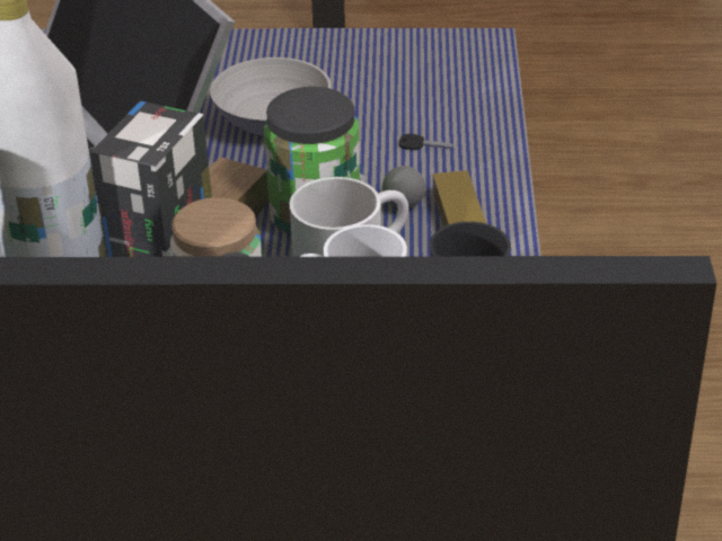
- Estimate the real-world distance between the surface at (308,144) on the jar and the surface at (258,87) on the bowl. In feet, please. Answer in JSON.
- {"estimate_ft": 0.9}
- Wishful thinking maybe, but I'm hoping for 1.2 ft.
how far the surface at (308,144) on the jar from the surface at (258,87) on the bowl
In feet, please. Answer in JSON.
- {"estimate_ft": 0.9}
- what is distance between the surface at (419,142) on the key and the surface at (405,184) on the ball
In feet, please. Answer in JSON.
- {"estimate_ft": 0.4}
